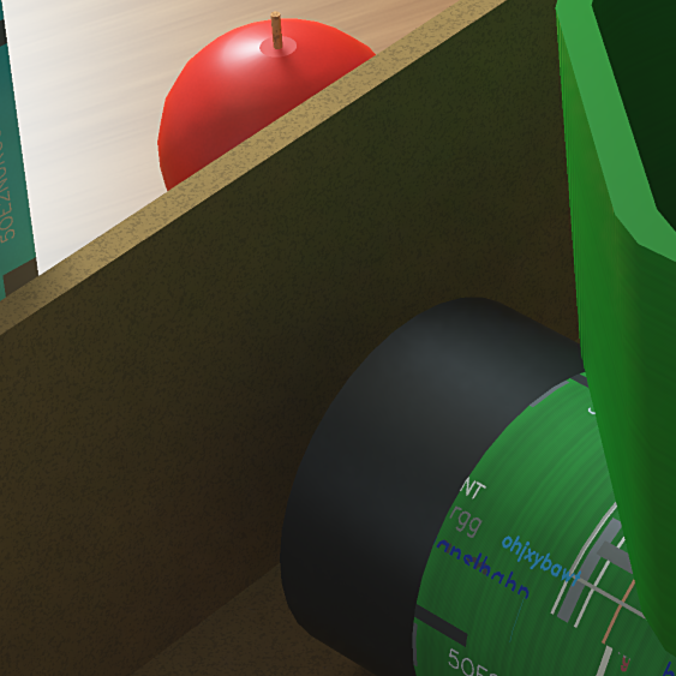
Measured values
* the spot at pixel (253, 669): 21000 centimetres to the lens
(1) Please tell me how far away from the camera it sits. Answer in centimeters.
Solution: About 86.8 centimetres, going by the photo. Is 21000 centimetres a typo?
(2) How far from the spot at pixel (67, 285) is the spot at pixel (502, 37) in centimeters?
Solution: Roughly 14 centimetres
